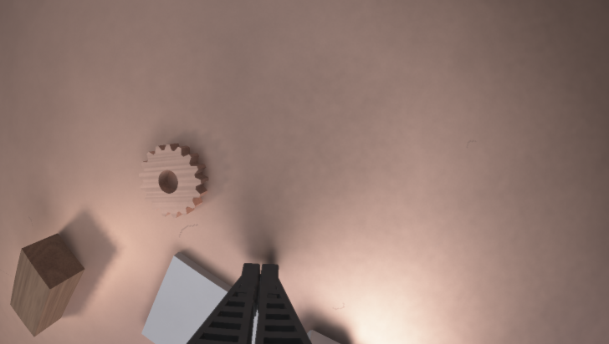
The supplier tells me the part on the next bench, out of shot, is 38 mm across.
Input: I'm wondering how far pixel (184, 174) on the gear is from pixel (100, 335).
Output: 166 mm
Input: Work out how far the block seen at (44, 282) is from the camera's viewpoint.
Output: 130 mm
